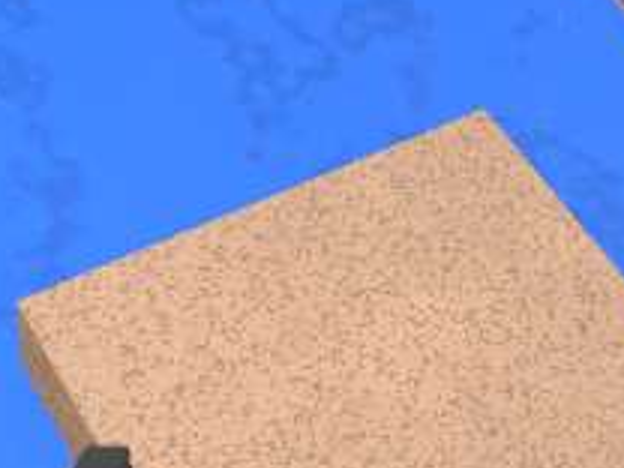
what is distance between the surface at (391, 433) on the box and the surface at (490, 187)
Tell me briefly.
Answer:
Looks like 10.1cm.
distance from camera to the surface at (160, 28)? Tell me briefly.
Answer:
That's 52.5cm.
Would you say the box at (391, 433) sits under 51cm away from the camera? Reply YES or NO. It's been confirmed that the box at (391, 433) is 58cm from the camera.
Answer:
NO
